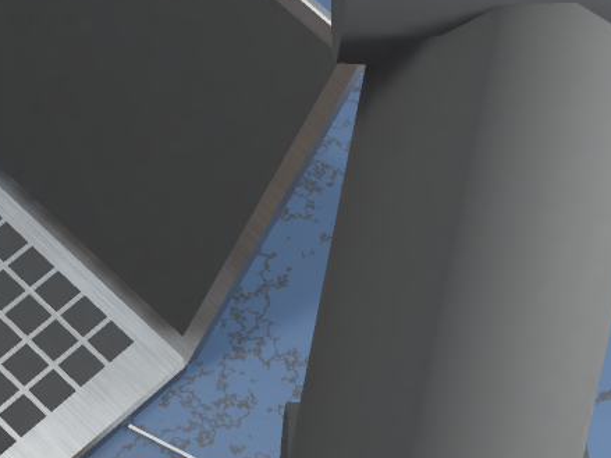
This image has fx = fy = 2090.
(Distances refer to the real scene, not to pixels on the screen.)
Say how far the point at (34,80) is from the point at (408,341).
53.8 cm
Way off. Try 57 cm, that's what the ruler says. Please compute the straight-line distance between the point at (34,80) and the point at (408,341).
57 cm
